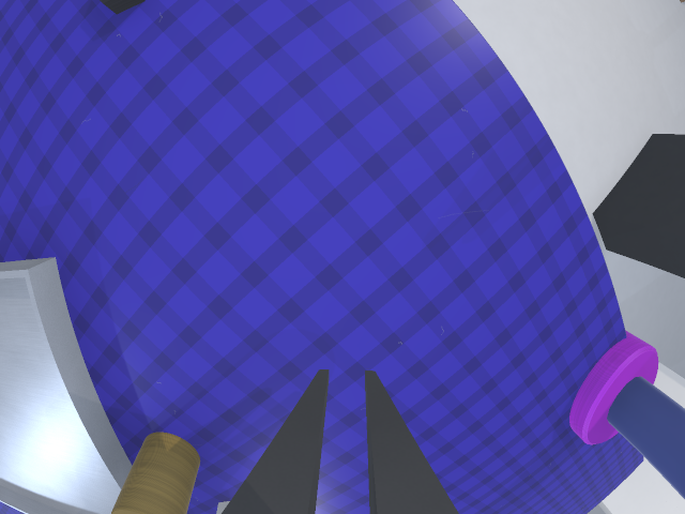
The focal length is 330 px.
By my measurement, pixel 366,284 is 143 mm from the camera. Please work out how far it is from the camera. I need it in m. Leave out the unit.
0.143

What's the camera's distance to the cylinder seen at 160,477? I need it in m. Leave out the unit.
0.122

